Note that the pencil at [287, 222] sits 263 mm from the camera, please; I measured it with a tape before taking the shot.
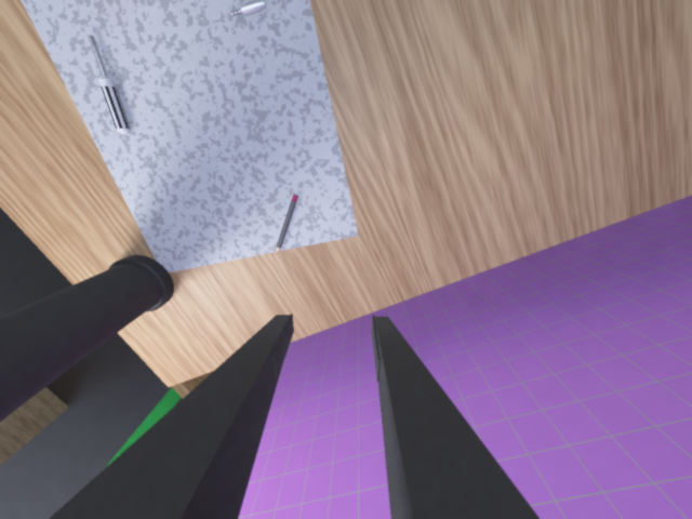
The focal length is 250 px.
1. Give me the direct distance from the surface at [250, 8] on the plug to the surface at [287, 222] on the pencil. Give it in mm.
174
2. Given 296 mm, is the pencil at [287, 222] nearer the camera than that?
Yes
